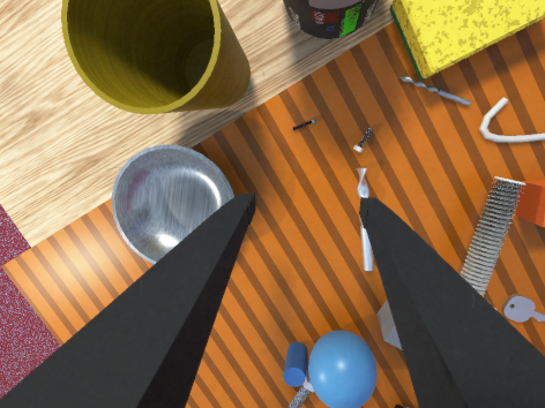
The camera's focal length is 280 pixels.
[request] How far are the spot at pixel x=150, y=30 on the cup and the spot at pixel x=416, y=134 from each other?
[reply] Approximately 20.3 centimeters.
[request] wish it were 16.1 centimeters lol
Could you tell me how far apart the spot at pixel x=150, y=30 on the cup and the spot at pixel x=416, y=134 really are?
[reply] Somewhere around 20.3 centimeters.
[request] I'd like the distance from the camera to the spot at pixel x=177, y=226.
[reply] Maybe 26.3 centimeters.
